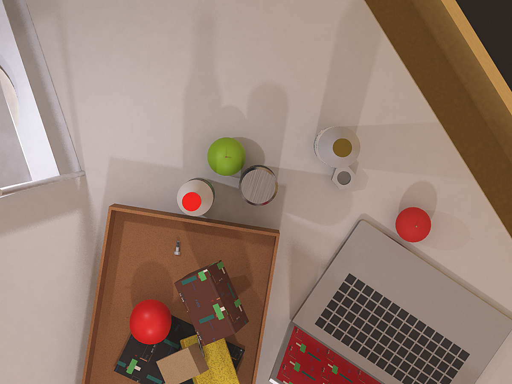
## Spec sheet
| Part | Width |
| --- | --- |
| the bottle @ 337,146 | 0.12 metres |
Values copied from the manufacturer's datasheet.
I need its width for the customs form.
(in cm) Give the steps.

Actual size = 12.0 cm (from the question)
There's nothing to calculate: the width is 12.0 cm.
